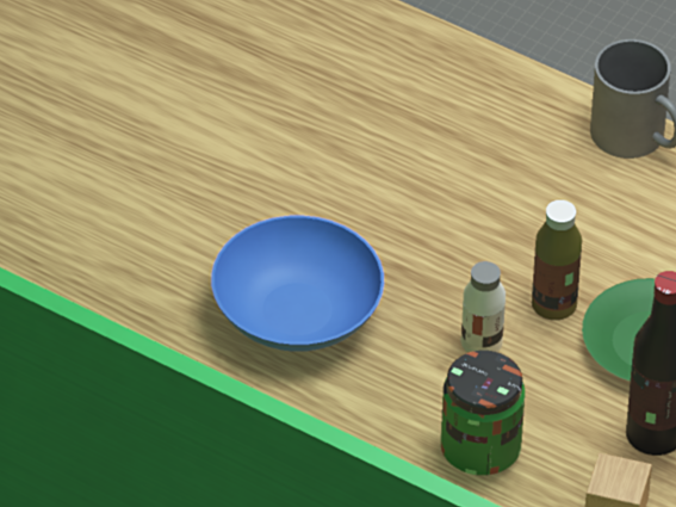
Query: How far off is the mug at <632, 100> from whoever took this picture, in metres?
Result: 5.2 metres
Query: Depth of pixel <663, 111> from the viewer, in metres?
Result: 5.2 metres
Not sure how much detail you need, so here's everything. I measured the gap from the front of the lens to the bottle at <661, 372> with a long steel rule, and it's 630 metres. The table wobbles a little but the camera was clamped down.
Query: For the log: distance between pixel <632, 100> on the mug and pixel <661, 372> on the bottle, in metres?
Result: 0.4 metres
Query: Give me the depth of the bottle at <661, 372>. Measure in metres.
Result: It looks closer to 4.9 metres, so I'd double-check that 630 metres.
